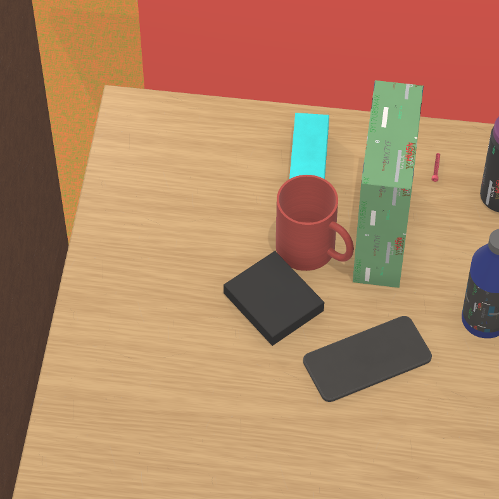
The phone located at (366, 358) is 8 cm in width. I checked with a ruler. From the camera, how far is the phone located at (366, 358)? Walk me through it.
Actual span = 8.0 cm, as given
Opposite edges: (357, 333), (377, 383)
Apparent span = sqrt((377 - 357)^2 + (383 - 333)^2) = 54 px
Focal length ≈ 1810 px
Distance from the camera = focal length * actual span / apparent span = 1810 * 8.0 / 54 = 268.1 cm
